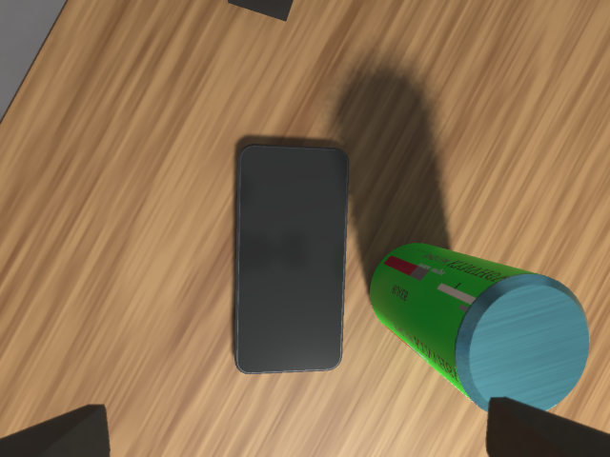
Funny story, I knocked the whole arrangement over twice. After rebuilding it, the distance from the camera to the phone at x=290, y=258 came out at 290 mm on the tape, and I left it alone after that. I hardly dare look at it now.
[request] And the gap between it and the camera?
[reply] The depth is 290 mm.
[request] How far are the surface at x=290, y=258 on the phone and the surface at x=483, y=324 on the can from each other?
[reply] 137 mm
